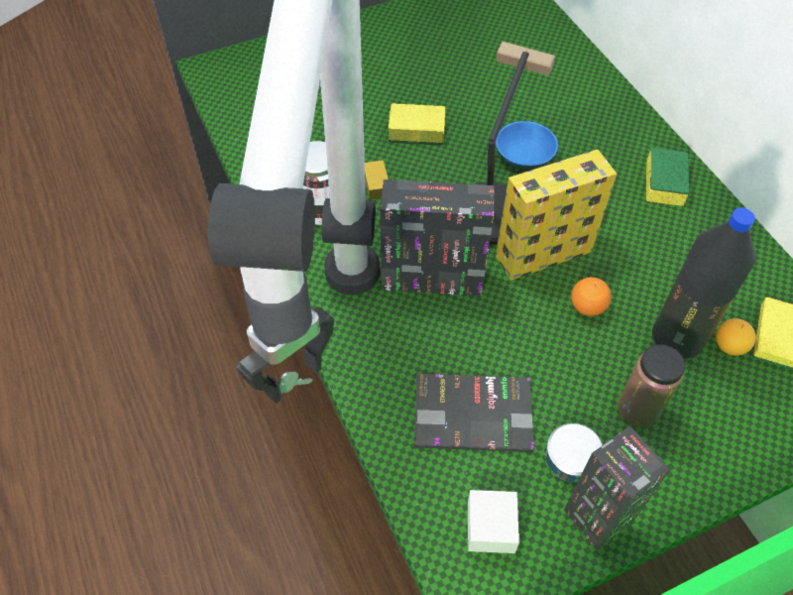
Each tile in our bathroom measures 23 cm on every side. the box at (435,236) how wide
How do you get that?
Distance from the camera ≈ 129.4 cm
Edges: (381, 234), (489, 241)
Size in pixels = √((489 - 381)² + (241 - 234)²) = 108 px
Focal length ≈ 810 px
Real size = distance from the camera · size in pixels / focal length = 129.4 · 108 / 810 = 17.3 cm
